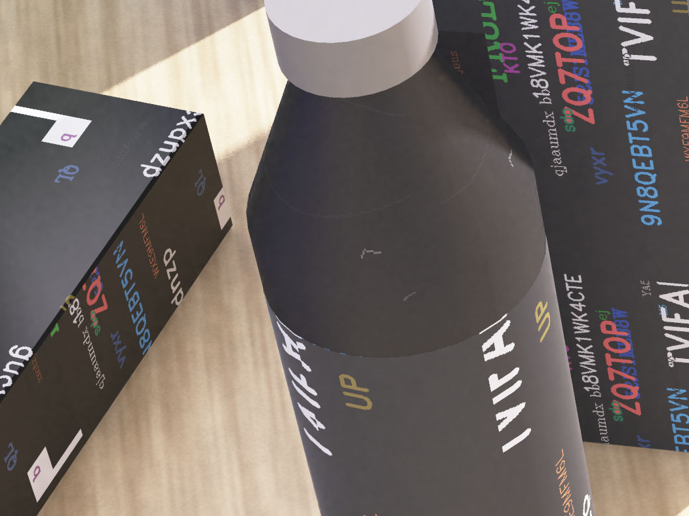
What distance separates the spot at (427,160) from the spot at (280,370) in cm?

17.1

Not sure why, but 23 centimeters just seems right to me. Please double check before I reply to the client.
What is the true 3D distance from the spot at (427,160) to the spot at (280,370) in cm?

17.1

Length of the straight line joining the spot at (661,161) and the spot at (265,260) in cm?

9.2

